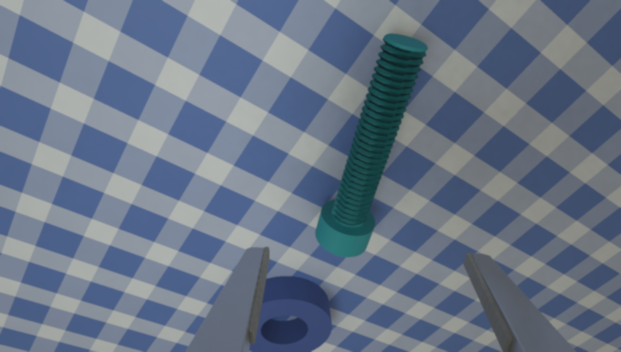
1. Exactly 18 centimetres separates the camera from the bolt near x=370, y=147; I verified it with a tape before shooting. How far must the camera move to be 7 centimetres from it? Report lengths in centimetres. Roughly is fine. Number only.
11
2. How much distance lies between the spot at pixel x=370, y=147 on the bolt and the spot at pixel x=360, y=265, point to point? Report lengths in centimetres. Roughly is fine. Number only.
10
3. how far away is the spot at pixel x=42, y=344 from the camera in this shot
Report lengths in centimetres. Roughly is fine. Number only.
28
